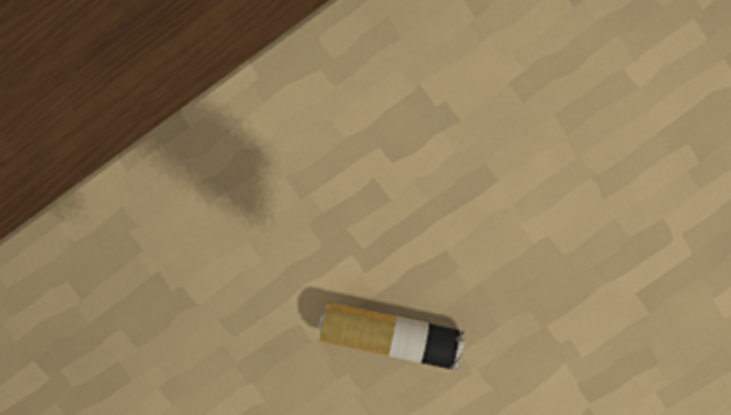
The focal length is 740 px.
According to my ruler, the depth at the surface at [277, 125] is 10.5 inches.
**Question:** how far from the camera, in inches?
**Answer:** 10.5 inches

